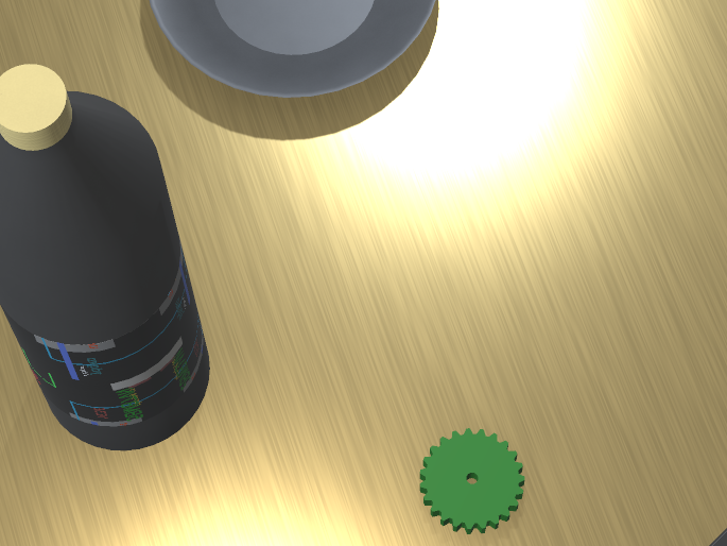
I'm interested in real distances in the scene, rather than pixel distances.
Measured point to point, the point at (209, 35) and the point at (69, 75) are 8.1 cm apart.
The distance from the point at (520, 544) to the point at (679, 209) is 20.6 cm.
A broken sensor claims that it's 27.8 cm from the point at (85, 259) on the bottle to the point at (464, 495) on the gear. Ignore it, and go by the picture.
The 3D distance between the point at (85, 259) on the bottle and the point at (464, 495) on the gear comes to 28.3 cm.
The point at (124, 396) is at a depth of 103.1 cm.
